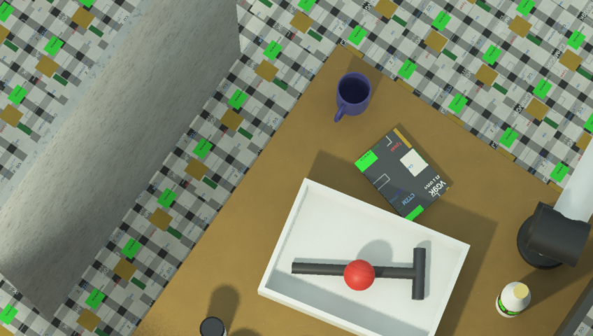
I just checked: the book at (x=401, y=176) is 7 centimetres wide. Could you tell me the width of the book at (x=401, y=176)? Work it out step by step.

Real size = 7.0 cm (as stated)
Answer: 7.0 cm
